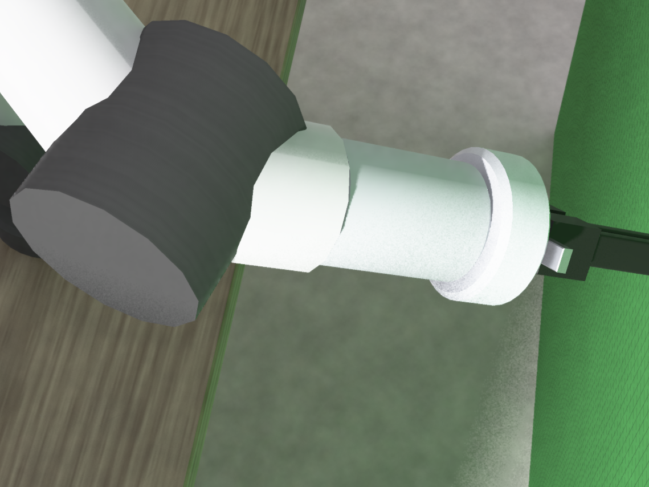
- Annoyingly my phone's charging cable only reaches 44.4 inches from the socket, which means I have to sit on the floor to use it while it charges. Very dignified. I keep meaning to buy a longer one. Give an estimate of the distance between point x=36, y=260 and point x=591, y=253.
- around 19.6 inches
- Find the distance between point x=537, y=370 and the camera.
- around 72.9 inches
